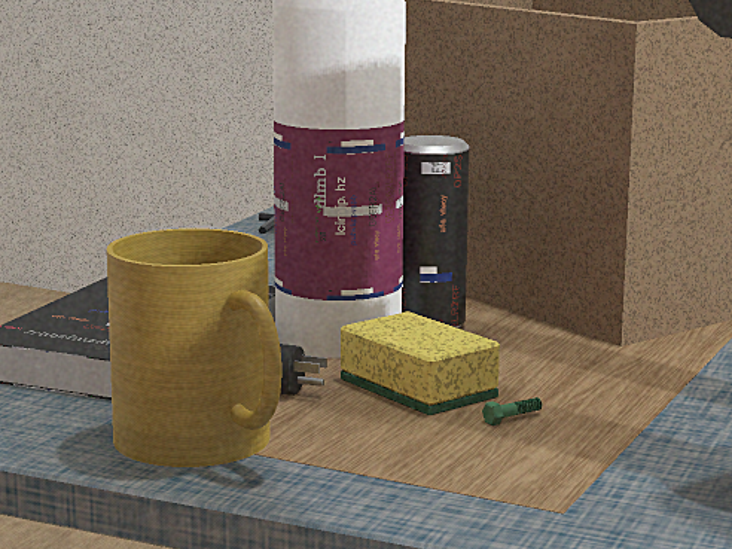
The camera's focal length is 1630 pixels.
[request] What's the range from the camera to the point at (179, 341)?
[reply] about 88.1 centimetres
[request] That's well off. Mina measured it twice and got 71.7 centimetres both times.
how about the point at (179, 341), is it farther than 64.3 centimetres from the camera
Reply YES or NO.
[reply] YES
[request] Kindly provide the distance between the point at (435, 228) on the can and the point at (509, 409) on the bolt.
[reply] about 15.7 centimetres
